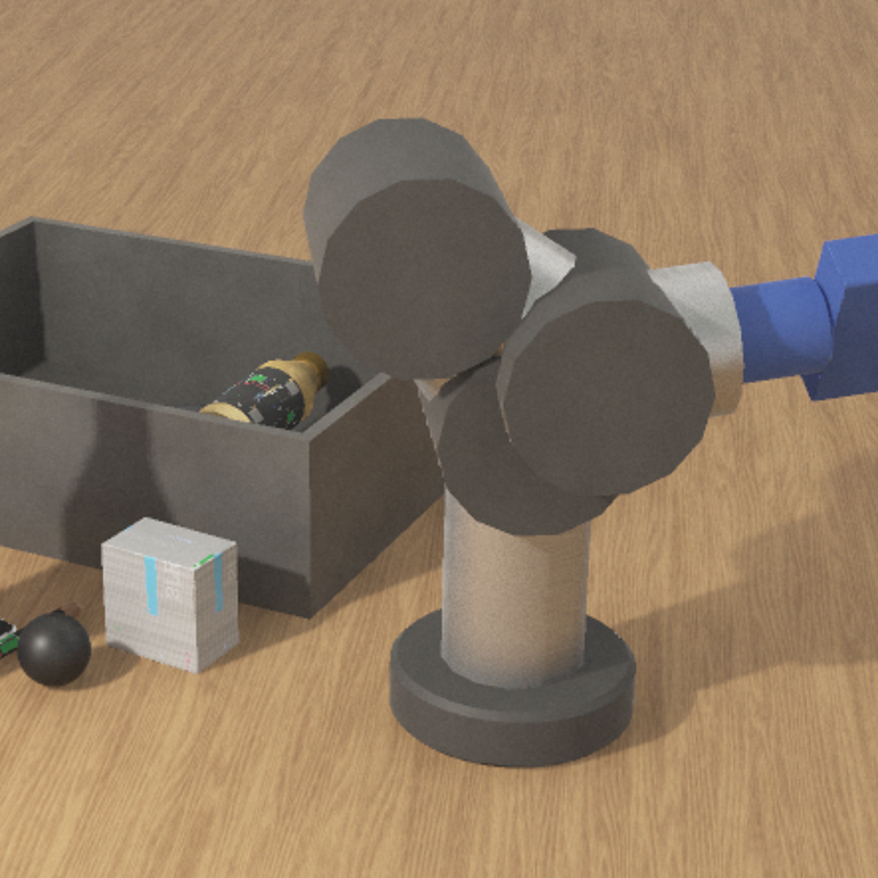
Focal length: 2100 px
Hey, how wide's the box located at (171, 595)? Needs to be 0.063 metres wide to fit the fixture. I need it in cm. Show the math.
Distance ≈ 124.9 cm
Endpoints: (104, 595), (236, 595)
Apparent span = 236 − 104 = 132 px
True span = distance × apparent span / focal length = 124.9 × 132 / 2100 = 7.9 cm
